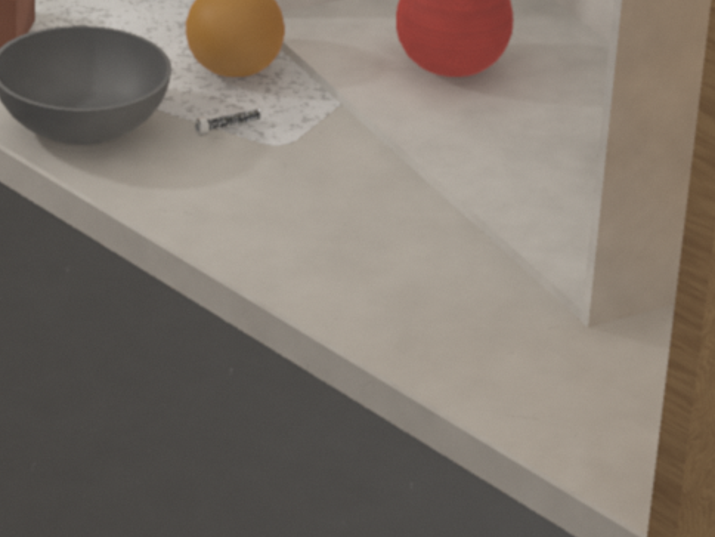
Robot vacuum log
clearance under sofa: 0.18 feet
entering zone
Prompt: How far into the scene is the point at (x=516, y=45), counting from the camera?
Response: The point at (x=516, y=45) sits about 7.4 feet away.

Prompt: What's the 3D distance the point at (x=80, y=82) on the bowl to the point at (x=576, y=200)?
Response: Approximately 1.2 feet.

